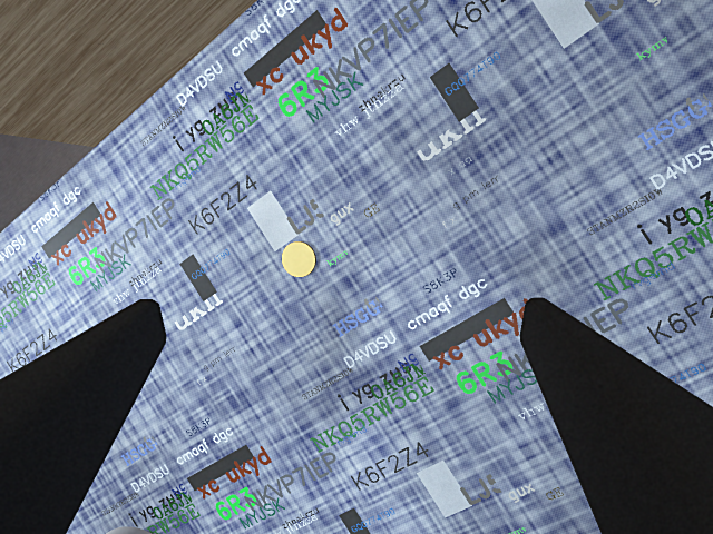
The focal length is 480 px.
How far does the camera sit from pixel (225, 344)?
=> 346 mm or so.
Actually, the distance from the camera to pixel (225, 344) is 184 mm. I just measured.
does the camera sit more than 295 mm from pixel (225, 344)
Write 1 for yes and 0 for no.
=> 0
